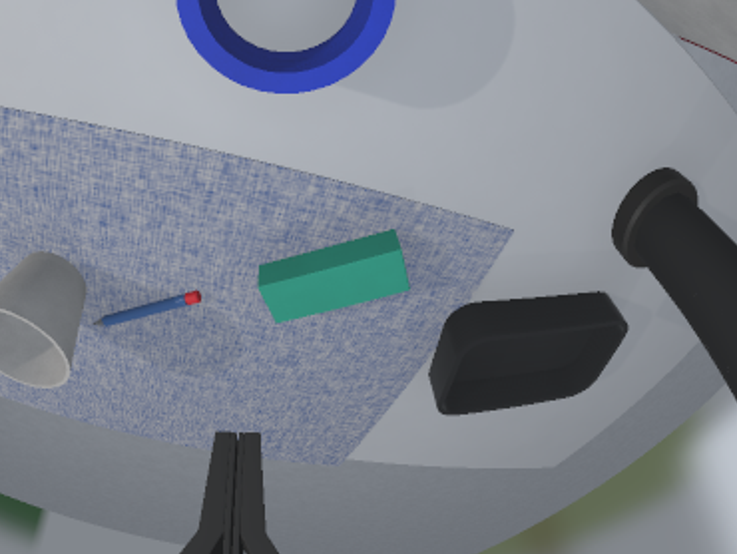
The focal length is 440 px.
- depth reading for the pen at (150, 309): 310 mm
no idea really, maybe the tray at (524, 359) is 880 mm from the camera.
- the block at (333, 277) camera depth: 291 mm
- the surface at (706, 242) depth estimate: 257 mm
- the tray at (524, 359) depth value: 430 mm
